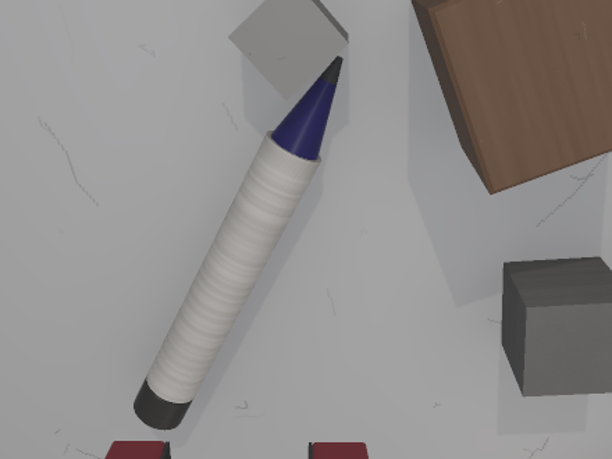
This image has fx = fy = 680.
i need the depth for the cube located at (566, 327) Looks like 182 mm.
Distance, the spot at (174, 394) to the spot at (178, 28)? My estimate is 110 mm.
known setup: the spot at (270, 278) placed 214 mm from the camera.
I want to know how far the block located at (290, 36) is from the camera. 166 mm.
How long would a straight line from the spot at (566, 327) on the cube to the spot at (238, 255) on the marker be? 92 mm
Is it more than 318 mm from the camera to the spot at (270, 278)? Nope
